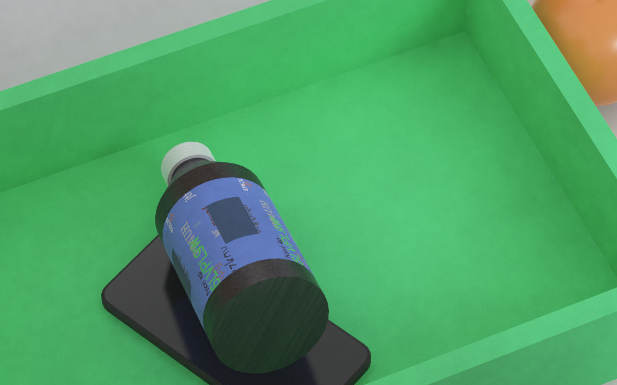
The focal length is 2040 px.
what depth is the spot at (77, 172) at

116.9 cm

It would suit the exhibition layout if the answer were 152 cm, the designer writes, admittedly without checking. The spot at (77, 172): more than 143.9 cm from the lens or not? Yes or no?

no

